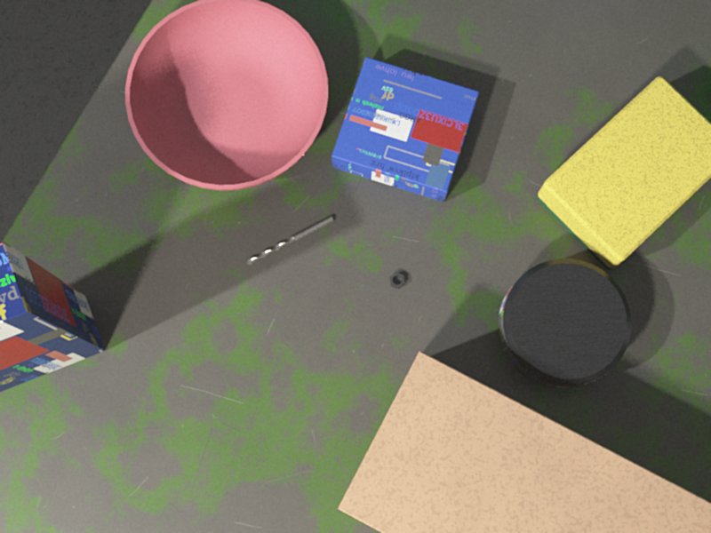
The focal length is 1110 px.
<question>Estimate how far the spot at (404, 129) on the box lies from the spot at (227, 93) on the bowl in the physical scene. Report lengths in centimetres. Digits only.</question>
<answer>13.3</answer>
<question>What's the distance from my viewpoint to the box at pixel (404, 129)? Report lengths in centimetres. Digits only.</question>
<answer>76</answer>
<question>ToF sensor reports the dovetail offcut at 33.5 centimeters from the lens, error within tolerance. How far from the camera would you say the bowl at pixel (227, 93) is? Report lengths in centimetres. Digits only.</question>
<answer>79</answer>
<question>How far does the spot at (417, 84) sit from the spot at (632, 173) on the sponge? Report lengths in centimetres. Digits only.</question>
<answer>15.8</answer>
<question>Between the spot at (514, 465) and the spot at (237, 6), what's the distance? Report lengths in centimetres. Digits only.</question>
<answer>36.4</answer>
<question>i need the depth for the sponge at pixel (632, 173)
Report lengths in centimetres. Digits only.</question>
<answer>74.4</answer>
